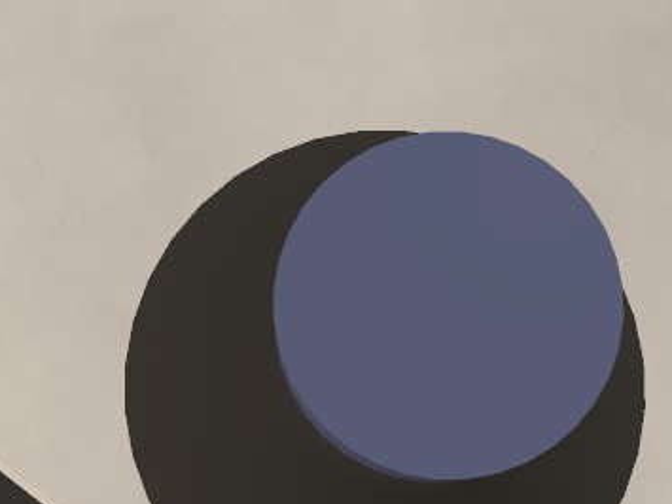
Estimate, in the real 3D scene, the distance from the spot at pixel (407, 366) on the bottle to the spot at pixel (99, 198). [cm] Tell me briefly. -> Roughly 31.3cm in a straight line.
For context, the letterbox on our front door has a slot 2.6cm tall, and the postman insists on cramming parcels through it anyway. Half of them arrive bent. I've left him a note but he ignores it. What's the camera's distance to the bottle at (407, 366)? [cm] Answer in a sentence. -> That's 16.2cm.
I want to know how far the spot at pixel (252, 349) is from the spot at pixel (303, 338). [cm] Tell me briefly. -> 7cm
